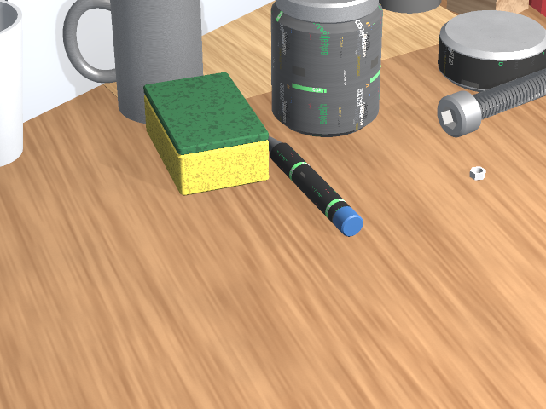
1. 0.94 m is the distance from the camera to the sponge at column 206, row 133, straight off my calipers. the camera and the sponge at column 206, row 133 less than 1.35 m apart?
Yes.
